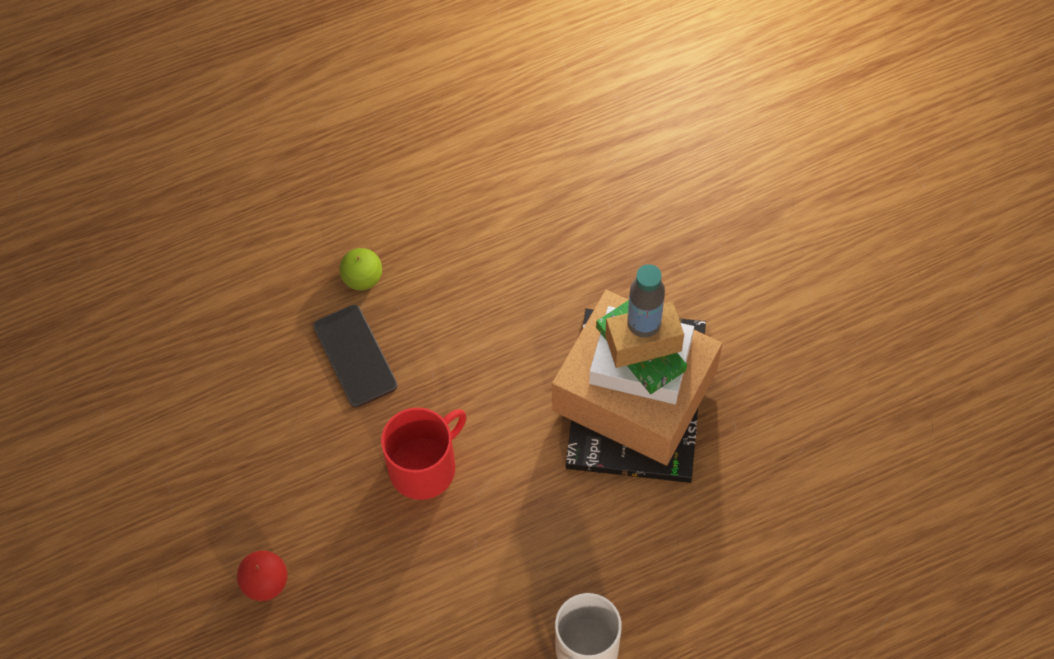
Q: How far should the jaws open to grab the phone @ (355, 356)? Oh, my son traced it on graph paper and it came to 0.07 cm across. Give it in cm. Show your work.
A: 0.07 cm can't be right, so I'll go by the picture.
Depth ~ 230.6 cm
Edge pixels: (332, 367), (377, 345)
Size in the image = sqrt((377 - 332)**2 + (367 - 345)**2) = 50 px
Focal length ~ 1650 px
True size = depth * size in the image / focal length = 230.6 * 50 / 1650 = 7.0 cm
